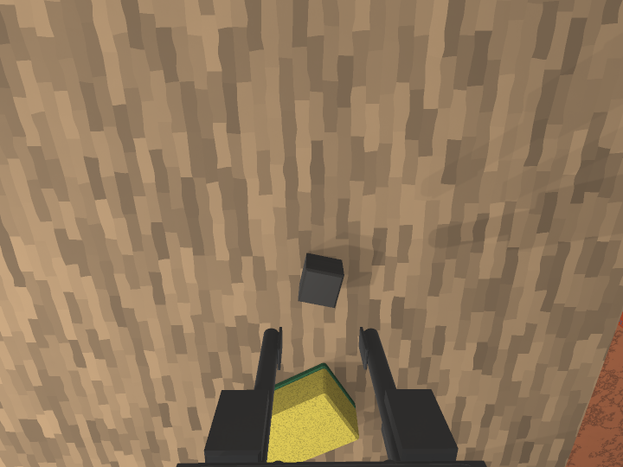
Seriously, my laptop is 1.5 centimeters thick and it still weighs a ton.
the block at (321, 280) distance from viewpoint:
24 centimeters.
